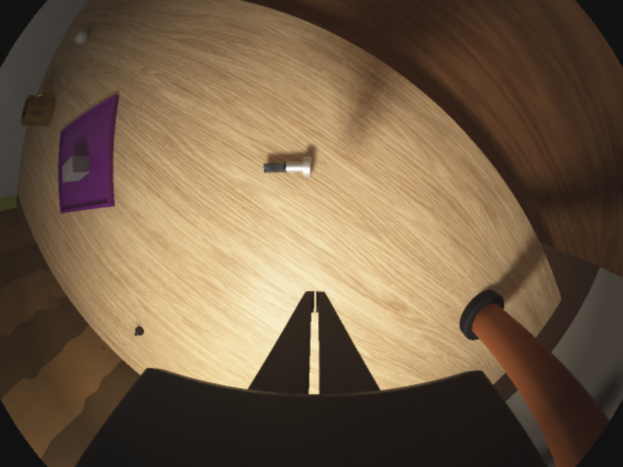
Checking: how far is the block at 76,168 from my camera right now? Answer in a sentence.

It's 211 millimeters away.

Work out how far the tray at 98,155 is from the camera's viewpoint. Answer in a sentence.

The tray at 98,155 sits about 238 millimeters away.

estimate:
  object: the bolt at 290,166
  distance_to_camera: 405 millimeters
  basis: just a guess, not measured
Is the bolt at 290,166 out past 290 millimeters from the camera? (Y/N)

N.

